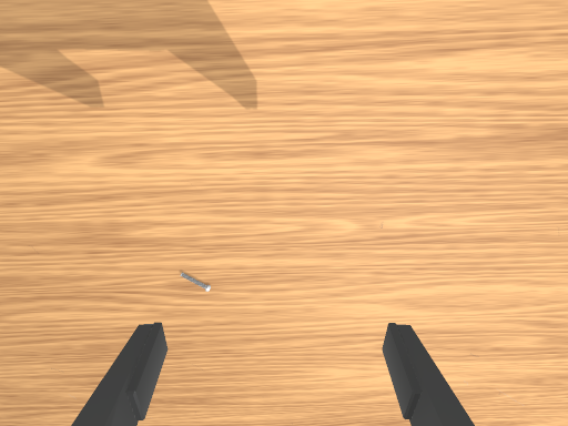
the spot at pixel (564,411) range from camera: 327 mm
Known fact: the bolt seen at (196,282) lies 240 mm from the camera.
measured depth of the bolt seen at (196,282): 240 mm
